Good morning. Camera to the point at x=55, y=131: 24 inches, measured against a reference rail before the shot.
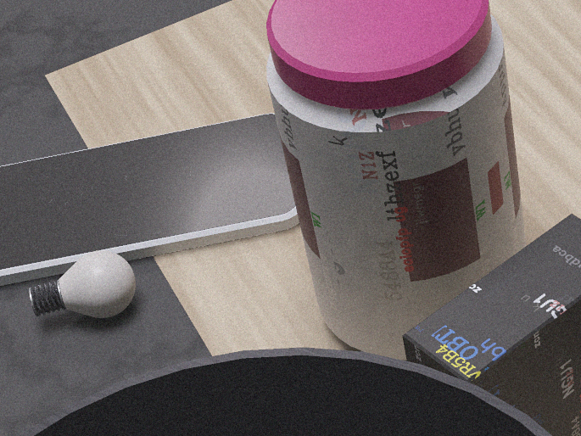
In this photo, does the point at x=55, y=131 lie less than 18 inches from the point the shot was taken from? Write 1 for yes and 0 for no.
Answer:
0
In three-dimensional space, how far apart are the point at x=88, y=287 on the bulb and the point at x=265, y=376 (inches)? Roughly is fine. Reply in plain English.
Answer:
Straight line: 6 inches.
